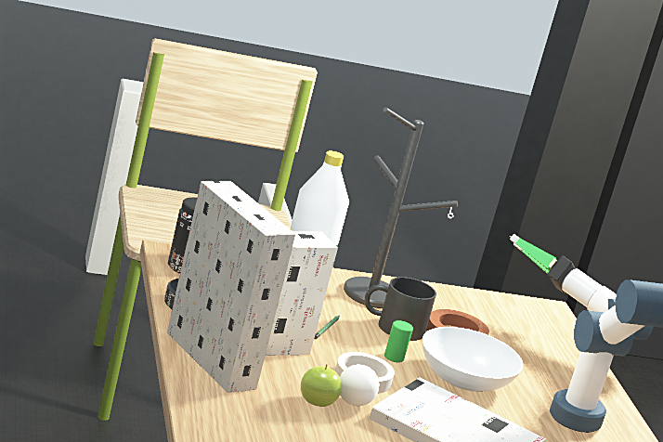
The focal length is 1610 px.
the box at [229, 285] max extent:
1 foot
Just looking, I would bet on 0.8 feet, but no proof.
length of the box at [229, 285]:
1 foot
